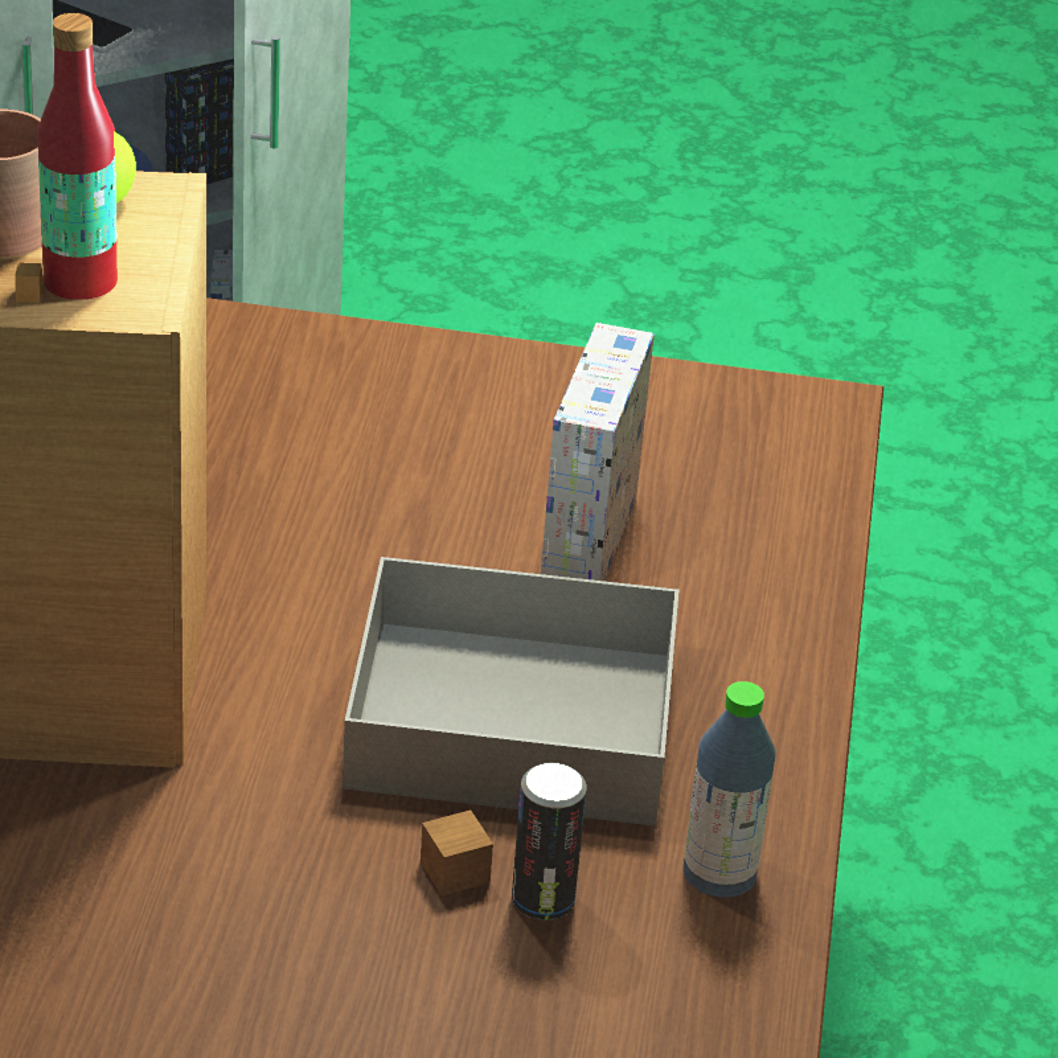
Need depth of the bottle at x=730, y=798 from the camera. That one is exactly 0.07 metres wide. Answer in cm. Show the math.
Physical span = 7.0 cm (as stated)
Endpoints: (694, 783), (769, 794)
Apparent span = √((769 − 694)² + (794 − 783)²) = 76 px
Focal length ≈ 2950 px
Distance from the camera = focal length × physical span ÷ apparent span = 2950 × 7.0 ÷ 76 = 271.7 cm
